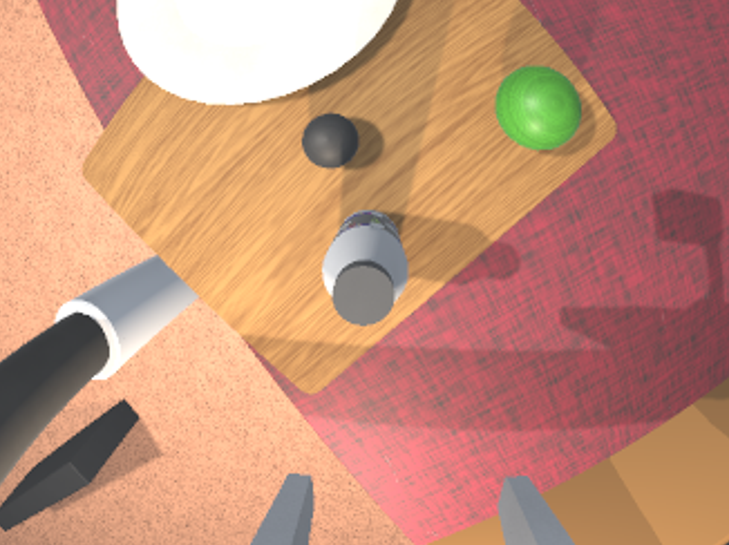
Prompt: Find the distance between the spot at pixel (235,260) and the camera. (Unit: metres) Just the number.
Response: 0.35

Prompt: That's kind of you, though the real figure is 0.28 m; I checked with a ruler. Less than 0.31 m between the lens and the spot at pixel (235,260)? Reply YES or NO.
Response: YES

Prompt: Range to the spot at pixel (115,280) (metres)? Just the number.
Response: 0.33

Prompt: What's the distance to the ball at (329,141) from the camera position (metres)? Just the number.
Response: 0.23

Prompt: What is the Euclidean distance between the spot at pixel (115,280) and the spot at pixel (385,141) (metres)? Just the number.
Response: 0.26

